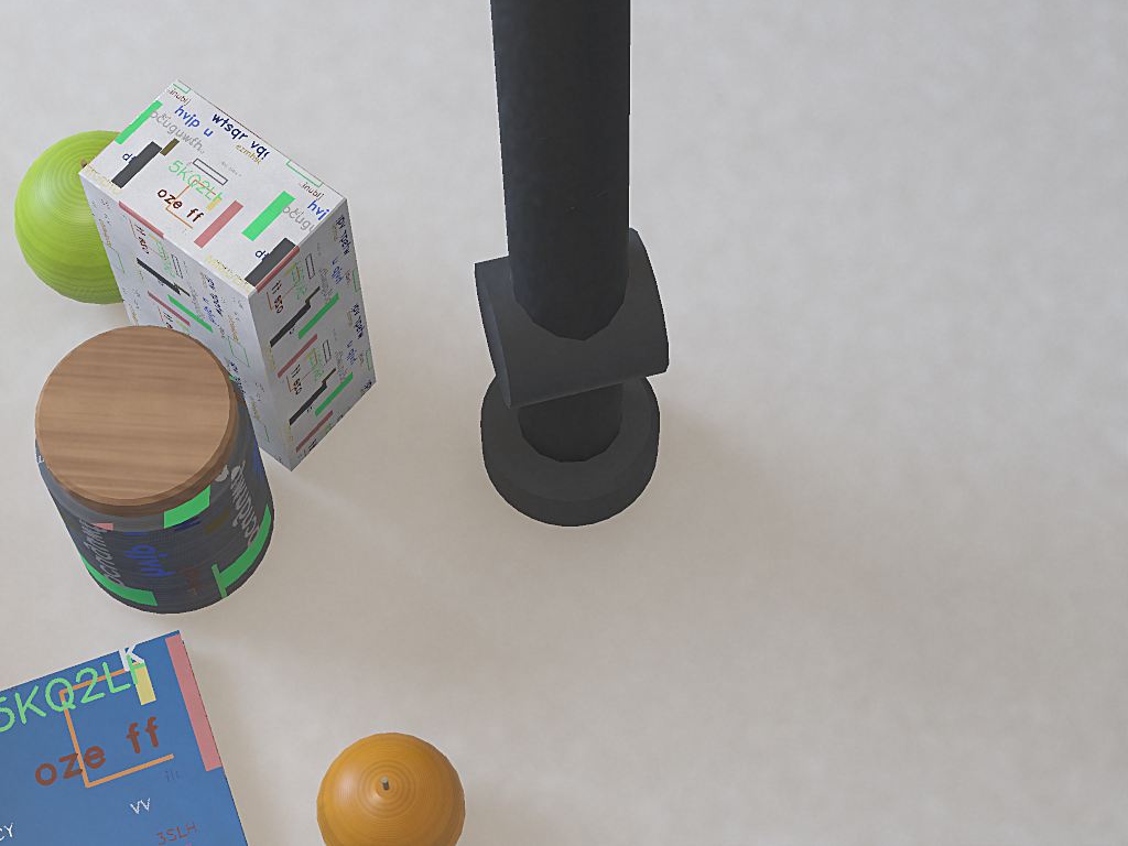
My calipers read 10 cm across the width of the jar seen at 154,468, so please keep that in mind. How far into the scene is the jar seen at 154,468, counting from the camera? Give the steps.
True size ~ 10.0 cm, as given
Opposite edges: (61, 514), (252, 423)
Size in pixels = sqrt((252 - 61)**2 + (514 - 423)**2) = 212 px
Focal length ~ 2280 px
Distance = focal length * true size / size in pixels = 2280 * 10.0 / 212 = 107.5 cm
